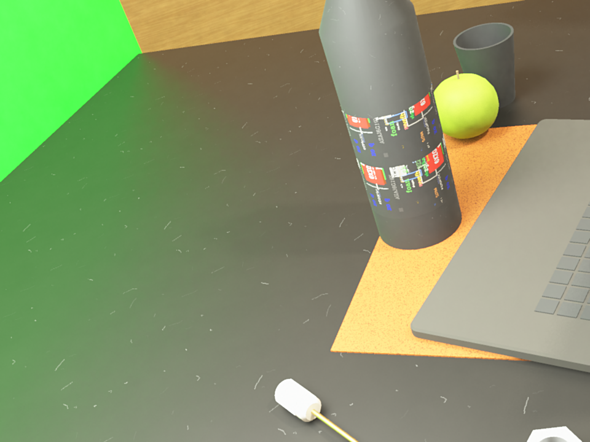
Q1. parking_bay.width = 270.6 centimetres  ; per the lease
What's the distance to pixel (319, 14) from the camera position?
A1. 342.4 centimetres

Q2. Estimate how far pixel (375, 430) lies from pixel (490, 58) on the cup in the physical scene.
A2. 50.2 centimetres

